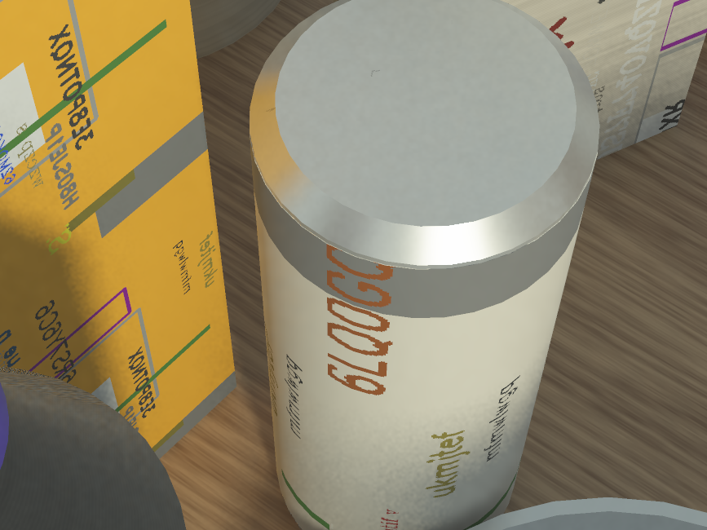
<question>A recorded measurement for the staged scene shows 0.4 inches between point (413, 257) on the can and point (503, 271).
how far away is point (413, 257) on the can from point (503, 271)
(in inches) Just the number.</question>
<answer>0.4</answer>
